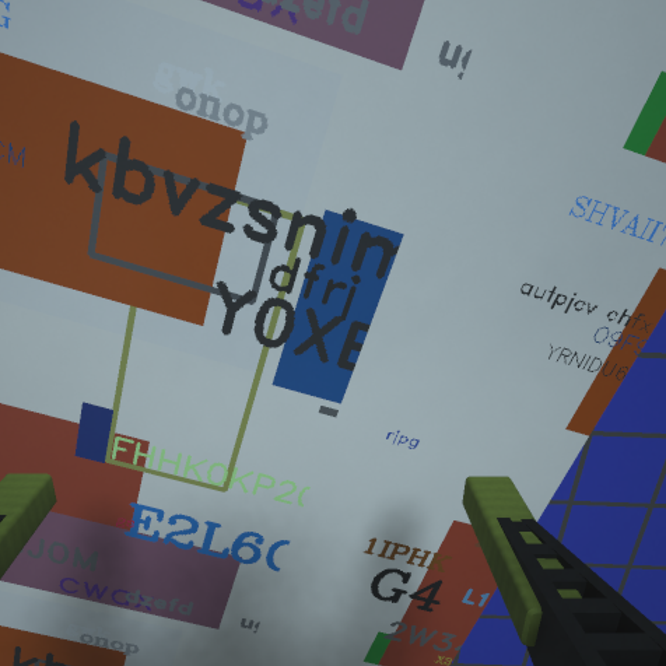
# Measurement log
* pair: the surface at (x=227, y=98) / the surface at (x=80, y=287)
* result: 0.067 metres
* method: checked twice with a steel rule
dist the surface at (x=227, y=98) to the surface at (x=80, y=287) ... 0.067 metres
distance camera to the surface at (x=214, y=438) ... 0.165 metres
